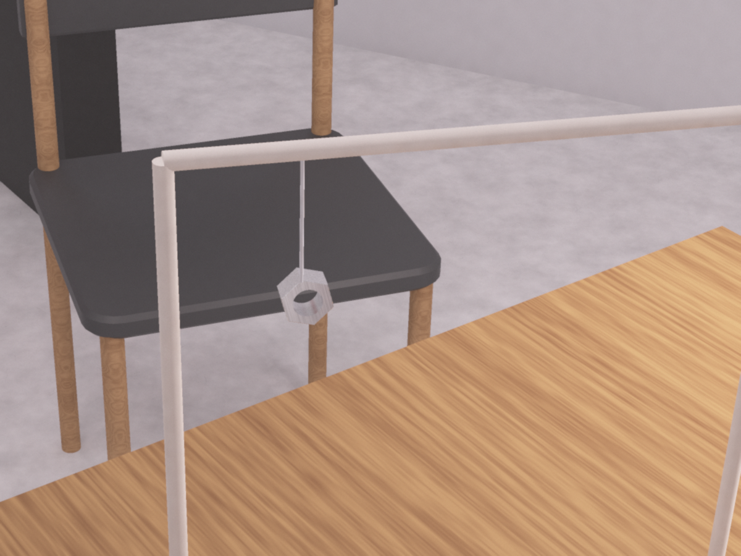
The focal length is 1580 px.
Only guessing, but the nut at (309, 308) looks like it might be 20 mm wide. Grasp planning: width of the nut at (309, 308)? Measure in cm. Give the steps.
Depth ≈ 83.4 cm
Edges: (282, 303), (328, 289)
Span in the image = √((328 - 282)² + (303 - 289)²) = 48 px
True span = depth × span in the image / focal length = 83.4 × 48 / 1580 = 2.5 cm
